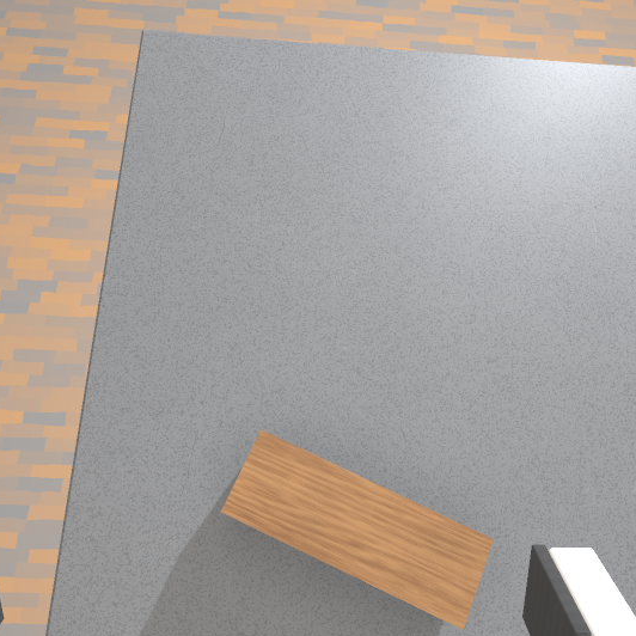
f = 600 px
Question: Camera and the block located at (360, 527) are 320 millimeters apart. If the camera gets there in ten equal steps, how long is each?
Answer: It works out to 32 millimeters.

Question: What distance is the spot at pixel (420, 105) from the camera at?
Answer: 449 millimeters from the camera.

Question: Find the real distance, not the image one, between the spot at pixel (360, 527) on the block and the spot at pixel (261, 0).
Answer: Straight line: 1624 millimeters.

